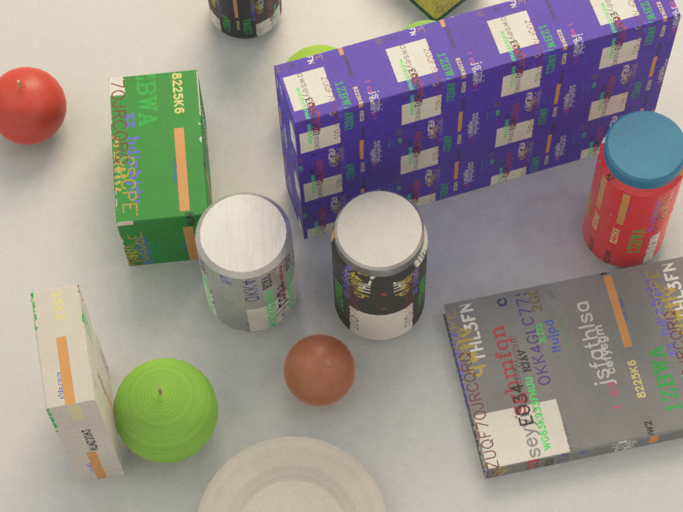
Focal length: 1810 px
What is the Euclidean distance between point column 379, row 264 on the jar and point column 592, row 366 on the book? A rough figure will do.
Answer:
0.2 metres
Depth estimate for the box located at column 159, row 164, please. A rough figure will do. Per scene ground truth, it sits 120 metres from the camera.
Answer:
That 120 metres doesn't fit this picture. I'd estimate 1.4 metres.
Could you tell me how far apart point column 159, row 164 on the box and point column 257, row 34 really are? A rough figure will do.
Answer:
0.2 metres
